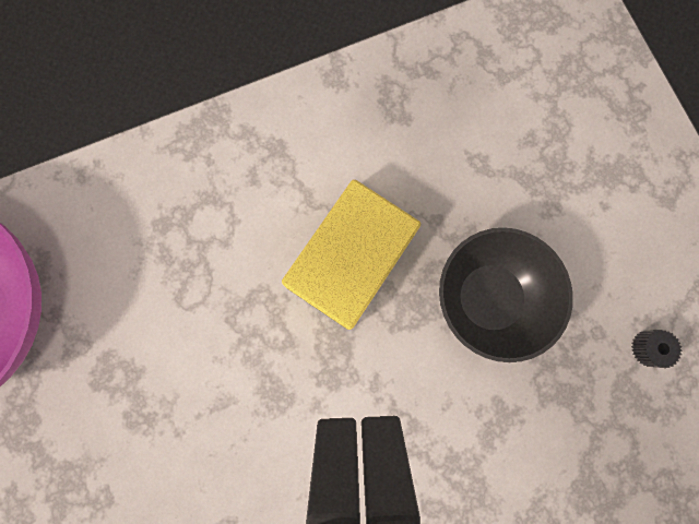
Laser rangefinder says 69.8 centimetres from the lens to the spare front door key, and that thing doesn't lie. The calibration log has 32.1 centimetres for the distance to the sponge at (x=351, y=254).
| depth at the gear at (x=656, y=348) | 32.8 centimetres |
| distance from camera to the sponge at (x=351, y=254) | 32.1 centimetres |
